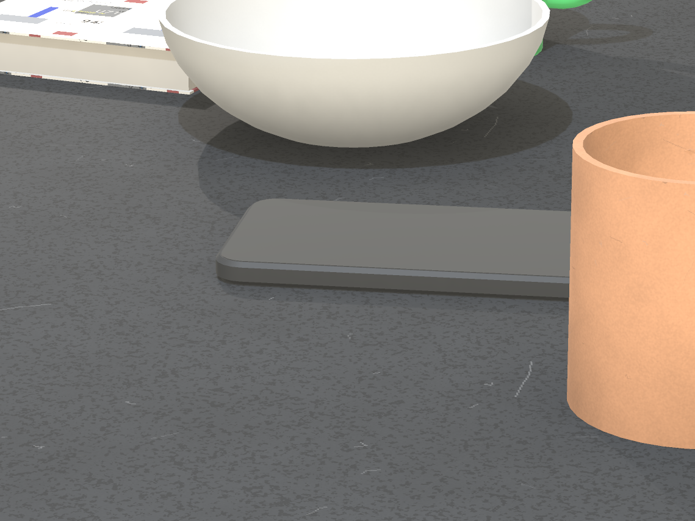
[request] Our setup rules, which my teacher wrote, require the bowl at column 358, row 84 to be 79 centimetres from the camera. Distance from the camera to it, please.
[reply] 102.4 centimetres
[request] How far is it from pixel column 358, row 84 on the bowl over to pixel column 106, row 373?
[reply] 22.6 centimetres
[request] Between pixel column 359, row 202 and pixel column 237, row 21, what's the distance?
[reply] 19.3 centimetres
